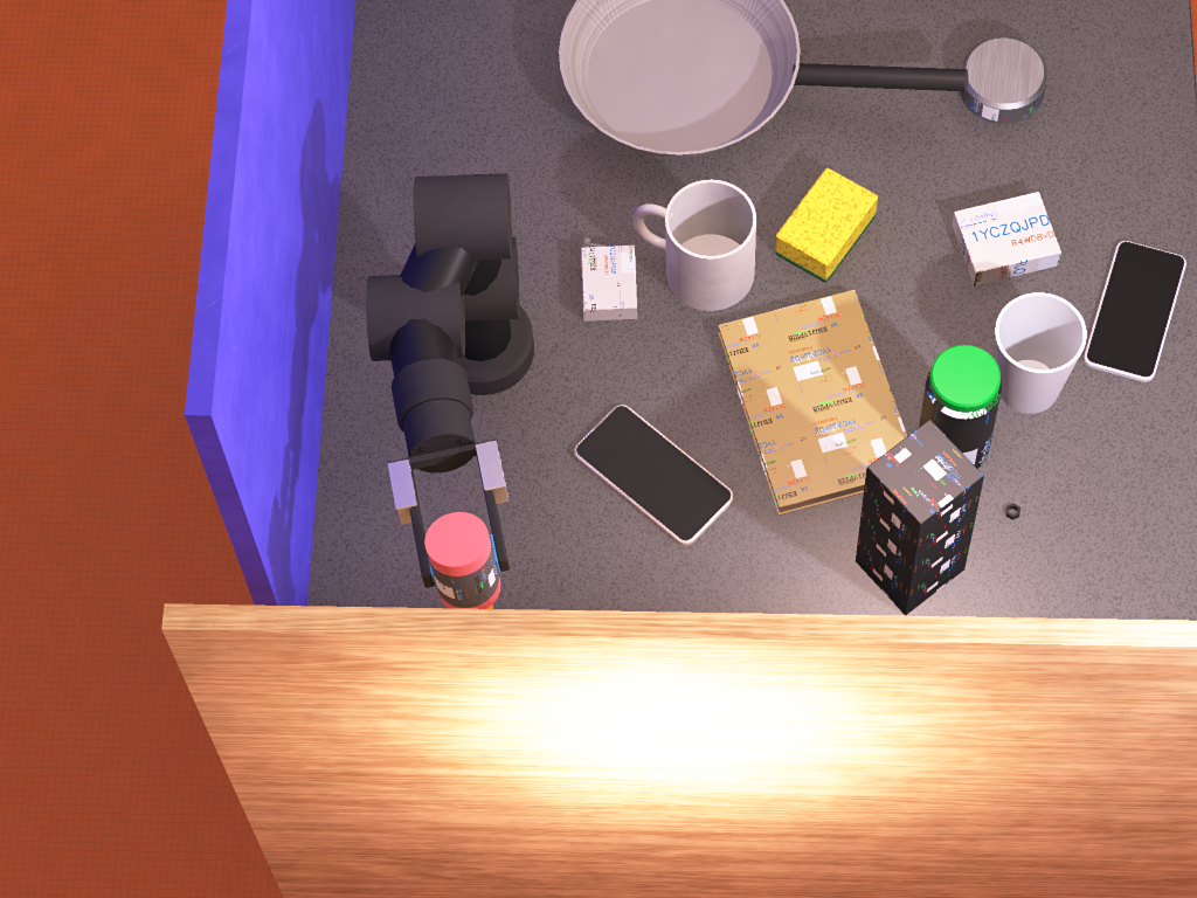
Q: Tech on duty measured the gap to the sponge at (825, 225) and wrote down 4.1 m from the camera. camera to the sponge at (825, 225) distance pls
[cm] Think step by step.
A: Depth = 410.0 cm (your figure)
There's nothing to calculate: the depth is 410.0 cm.
